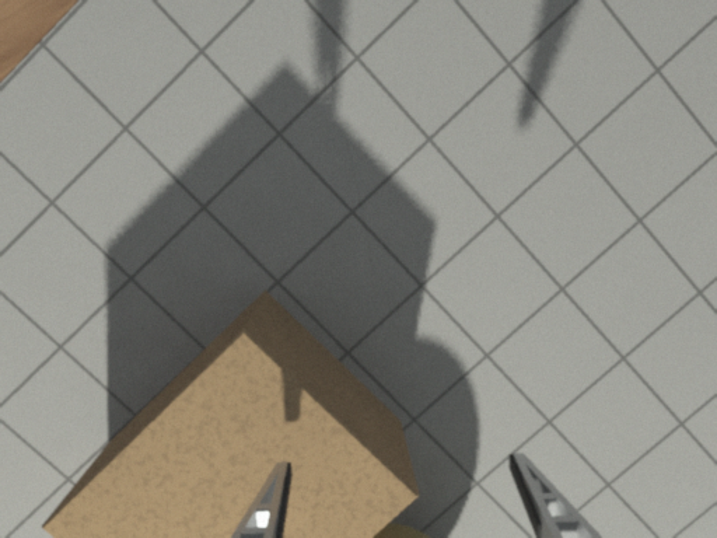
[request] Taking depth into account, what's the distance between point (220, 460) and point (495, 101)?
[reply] It's about 16.8 centimetres.
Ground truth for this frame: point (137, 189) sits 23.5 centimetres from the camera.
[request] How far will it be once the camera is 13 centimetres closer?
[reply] That comes to 10.5 centimetres.
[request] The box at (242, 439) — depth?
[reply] 19.2 centimetres from the camera.
